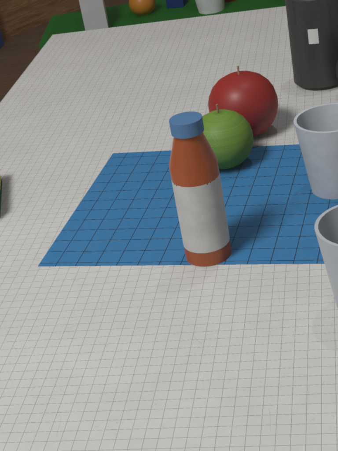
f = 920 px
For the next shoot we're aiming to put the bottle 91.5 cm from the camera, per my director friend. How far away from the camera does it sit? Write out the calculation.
True size ≈ 4.4 cm
Endpoints: (173, 193), (221, 185)
Apparent size = √((221 - 173)² + (193 - 185)²) = 49 px
Distance from the camera = focal length × true size / apparent size = 920 × 4.4 / 49 = 82.6 cm
